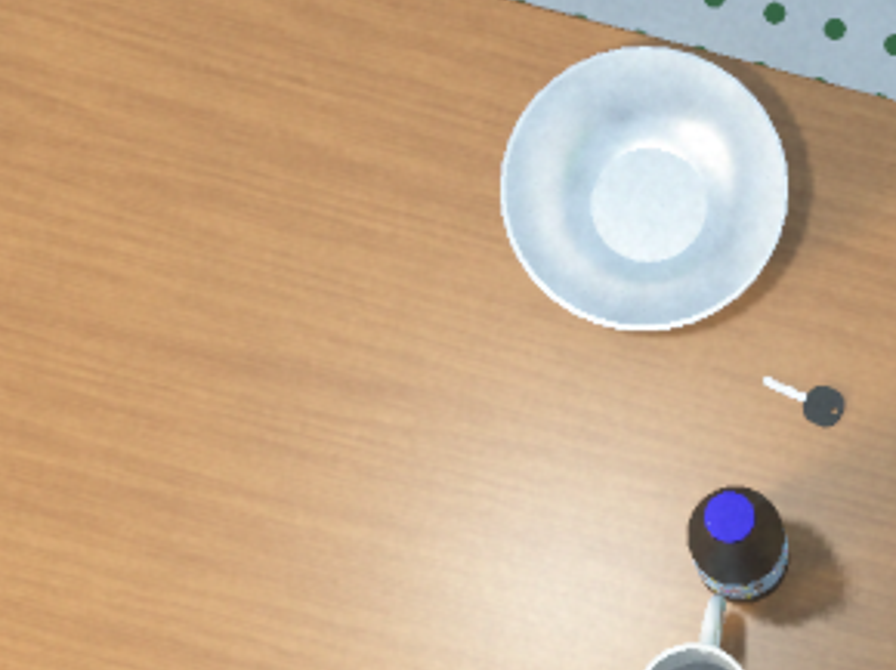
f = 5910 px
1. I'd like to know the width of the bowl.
0.18m, roughly.
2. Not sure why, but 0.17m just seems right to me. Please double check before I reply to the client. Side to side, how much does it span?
0.18m wide.
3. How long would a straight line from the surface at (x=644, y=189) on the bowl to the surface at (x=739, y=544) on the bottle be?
Approximately 0.33m.
